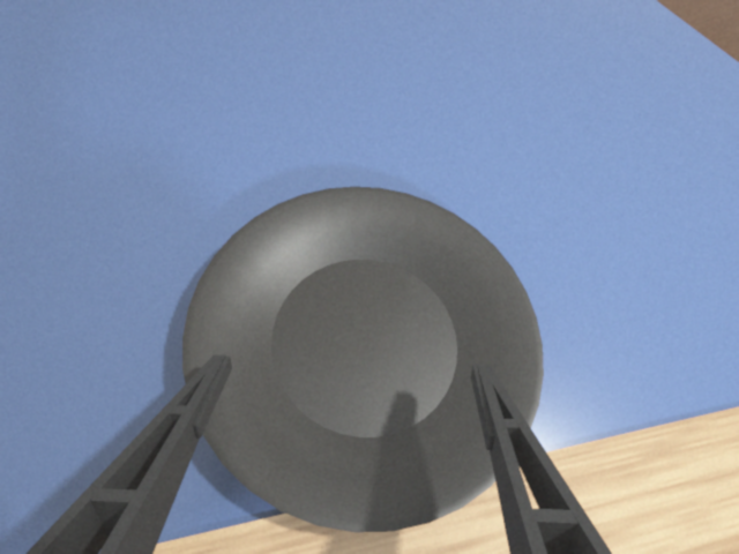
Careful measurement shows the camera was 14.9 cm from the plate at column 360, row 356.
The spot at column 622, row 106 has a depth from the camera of 23.3 cm.
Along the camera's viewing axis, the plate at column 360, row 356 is 14.9 cm out.
